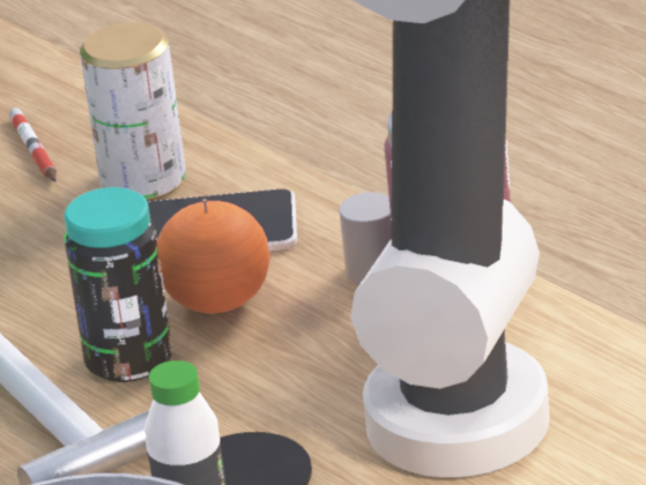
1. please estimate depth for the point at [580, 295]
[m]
3.5 meters
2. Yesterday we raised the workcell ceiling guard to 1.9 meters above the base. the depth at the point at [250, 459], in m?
2 meters
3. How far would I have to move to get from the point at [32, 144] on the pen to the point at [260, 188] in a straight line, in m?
0.2 meters
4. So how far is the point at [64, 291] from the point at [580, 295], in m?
1.4 meters
